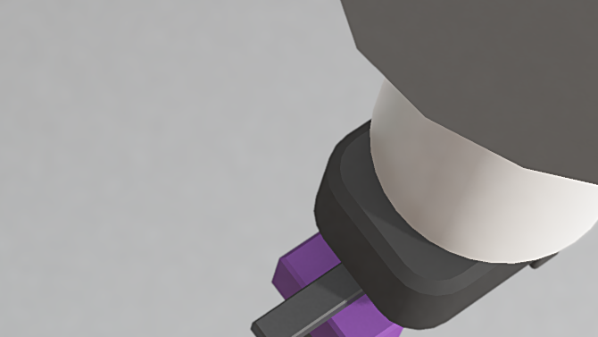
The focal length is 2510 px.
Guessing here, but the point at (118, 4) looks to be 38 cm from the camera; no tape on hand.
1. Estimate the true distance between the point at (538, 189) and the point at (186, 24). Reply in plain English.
In the real scene, the point at (538, 189) and the point at (186, 24) are separated by 158.8 cm, point to point.
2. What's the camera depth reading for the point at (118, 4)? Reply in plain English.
The camera depth at the point at (118, 4) is 209 cm.
